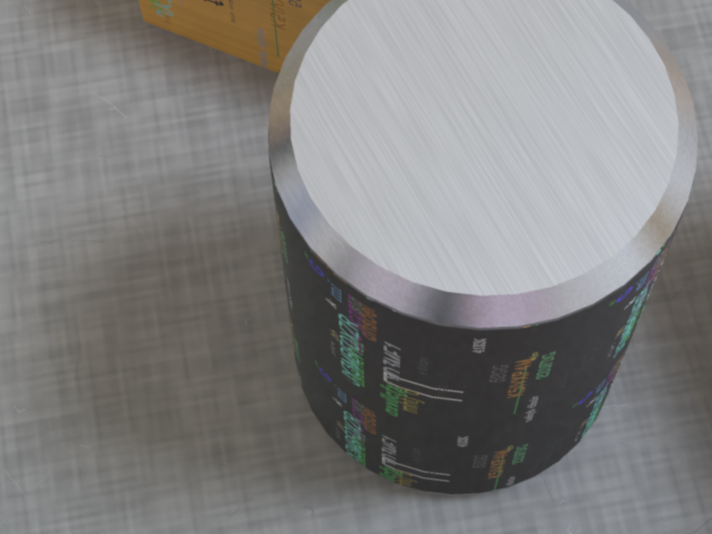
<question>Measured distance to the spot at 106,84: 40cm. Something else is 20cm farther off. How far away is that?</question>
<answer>It works out to 60cm.</answer>
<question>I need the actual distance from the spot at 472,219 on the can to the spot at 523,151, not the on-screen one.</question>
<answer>I get 1.6cm.</answer>
